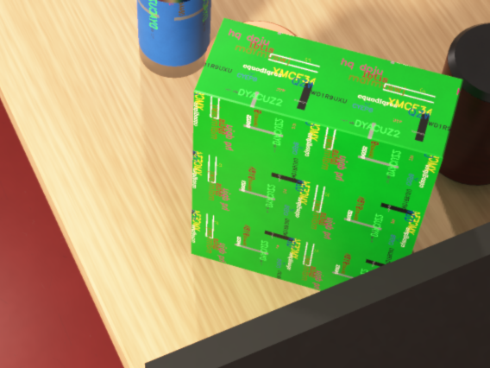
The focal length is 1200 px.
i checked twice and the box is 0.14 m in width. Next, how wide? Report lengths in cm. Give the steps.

Physical size ≈ 14.0 cm (your figure)
So the width is 14.0 cm.
